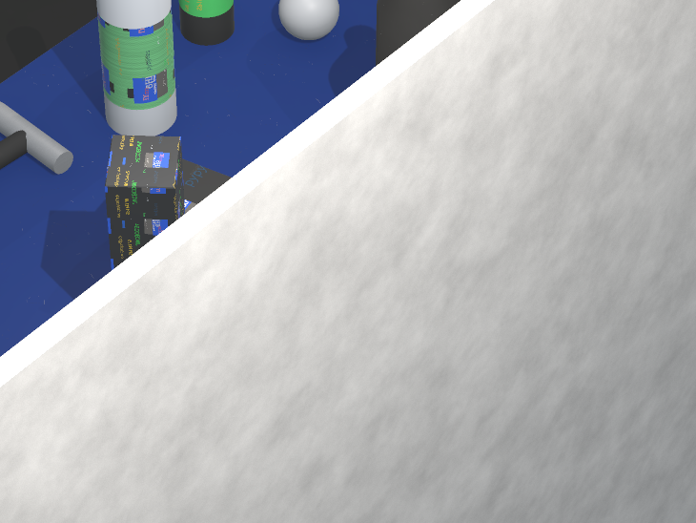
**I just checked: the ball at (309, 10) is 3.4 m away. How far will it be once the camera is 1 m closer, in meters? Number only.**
2.4

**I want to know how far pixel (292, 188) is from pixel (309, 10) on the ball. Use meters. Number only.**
1.06

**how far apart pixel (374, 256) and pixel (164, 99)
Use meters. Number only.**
0.79

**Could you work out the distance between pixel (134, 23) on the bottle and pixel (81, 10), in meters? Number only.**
1.79

